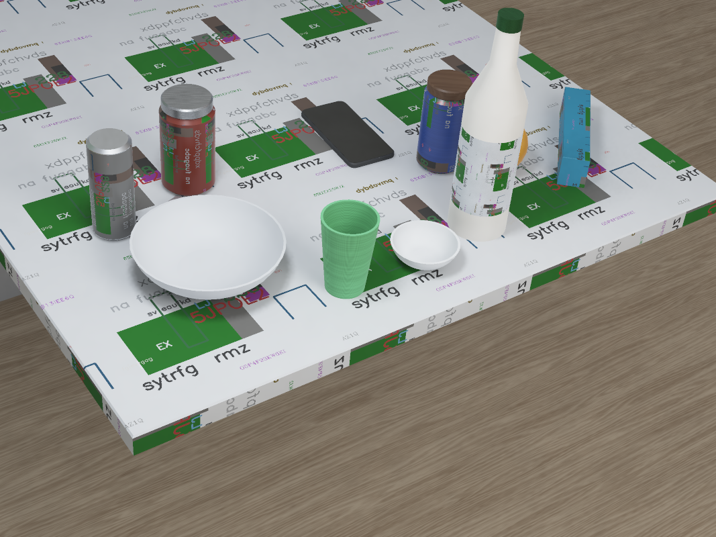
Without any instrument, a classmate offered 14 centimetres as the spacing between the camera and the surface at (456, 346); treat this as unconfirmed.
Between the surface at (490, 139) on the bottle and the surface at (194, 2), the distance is 73 centimetres.
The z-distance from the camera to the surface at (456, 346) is 244 centimetres.
